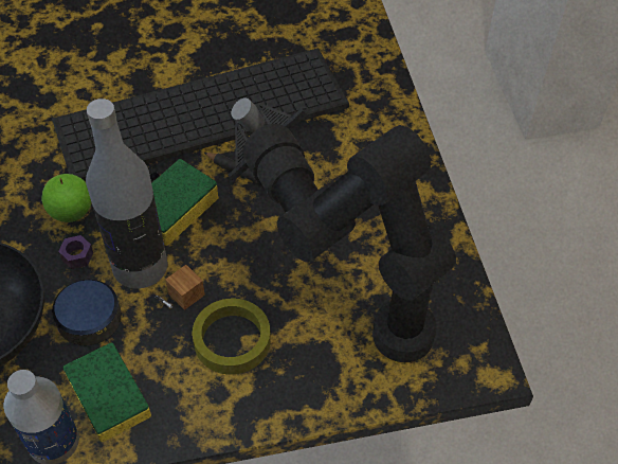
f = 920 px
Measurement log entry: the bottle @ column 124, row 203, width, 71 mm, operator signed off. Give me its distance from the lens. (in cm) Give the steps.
Physical size = 7.1 cm, as given
Endpoints: (92, 202), (150, 185)
Size in pixels = sqrt((150 - 92)^2 + (202 - 185)^2) = 60 px
Depth = focal length * physical size / size in pixels = 920 * 7.1 / 60 = 108.9 cm
